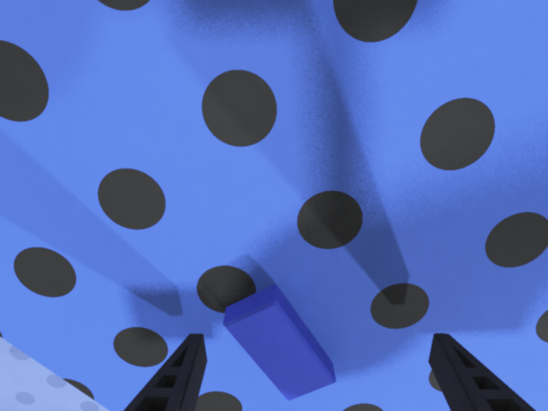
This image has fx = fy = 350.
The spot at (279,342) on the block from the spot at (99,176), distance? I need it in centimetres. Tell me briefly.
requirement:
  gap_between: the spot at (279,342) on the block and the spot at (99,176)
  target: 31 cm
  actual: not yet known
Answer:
roughly 9.1 cm
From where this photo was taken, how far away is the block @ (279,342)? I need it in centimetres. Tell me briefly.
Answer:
Estimated at 13.6 cm.
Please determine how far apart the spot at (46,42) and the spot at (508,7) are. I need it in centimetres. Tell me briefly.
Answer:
approx 13.5 cm
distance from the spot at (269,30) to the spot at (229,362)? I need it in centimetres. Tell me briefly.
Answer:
Just about 13.6 cm.
